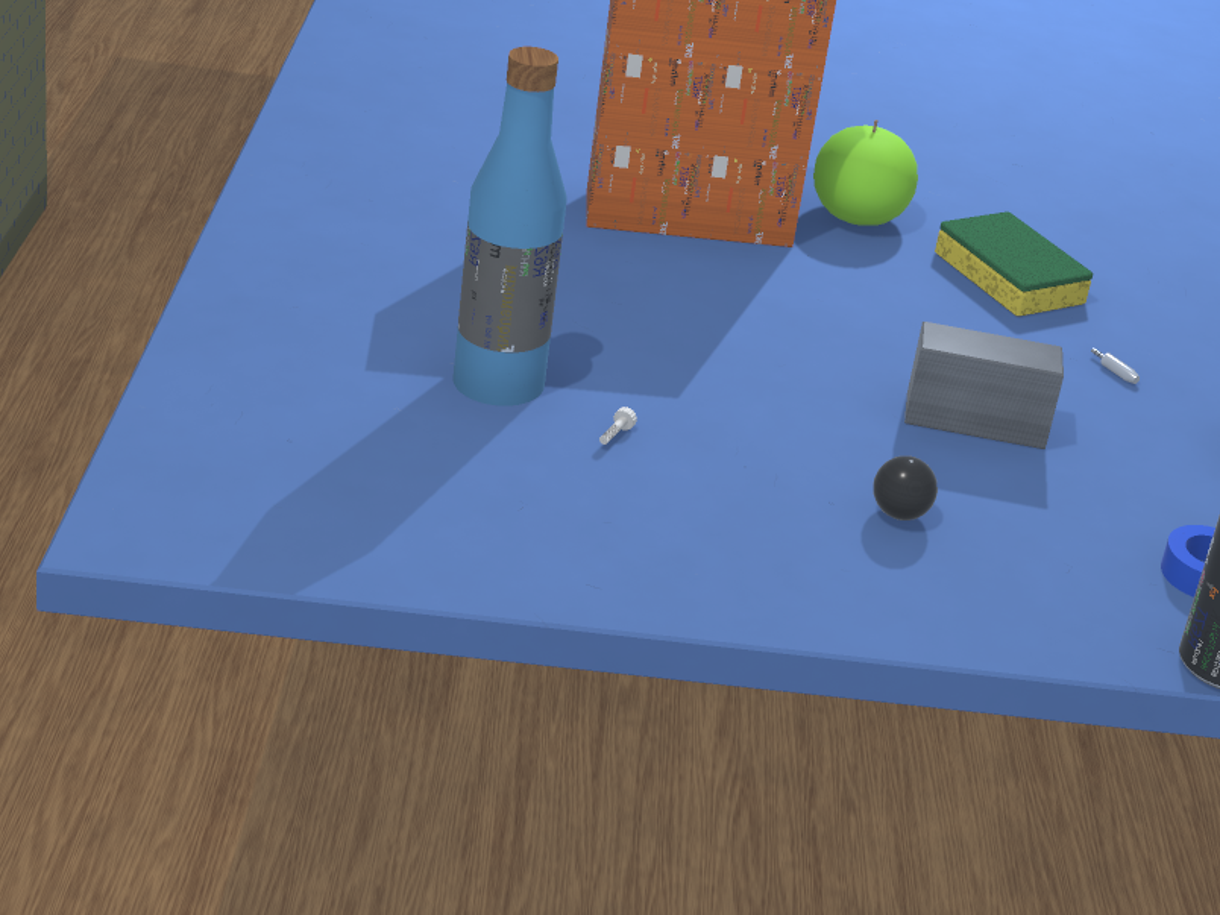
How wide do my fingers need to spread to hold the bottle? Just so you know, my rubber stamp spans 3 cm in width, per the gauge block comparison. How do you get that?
Depth ≈ 128.4 cm
Opposite edges: (467, 221), (562, 231)
Size in pixels = sqrt((562 - 467)^2 + (231 - 221)^2) = 96 px
Focal length ≈ 2070 px
Real size = depth * size in pixels / focal length = 128.4 * 96 / 2070 = 6.0 cm
